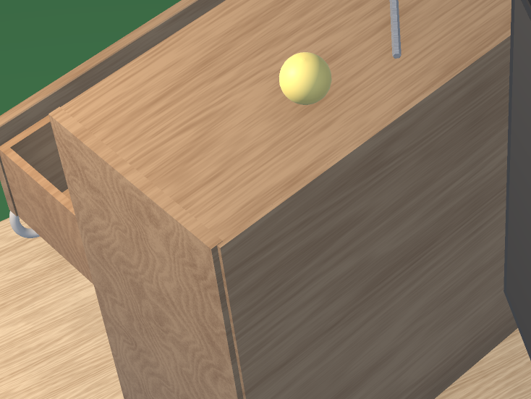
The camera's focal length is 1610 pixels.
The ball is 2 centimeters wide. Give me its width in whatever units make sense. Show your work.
True size: about 2.0 cm, as given
So the width is 2.0 cm.
